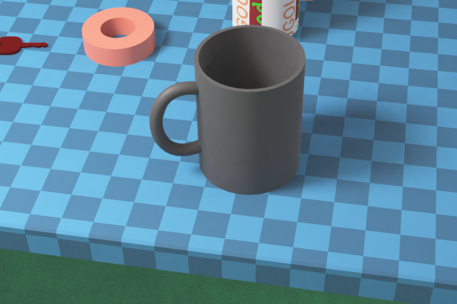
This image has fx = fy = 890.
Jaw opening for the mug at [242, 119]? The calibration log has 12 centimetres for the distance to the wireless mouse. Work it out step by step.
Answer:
Depth ~ 63.7 cm
Endpoints: (153, 103), (301, 112)
Span in the image = sqrt((301 - 153)**2 + (112 - 103)**2) = 148 px
Actual span = depth * span in the image / focal length = 63.7 * 148 / 890 = 10.6 cm
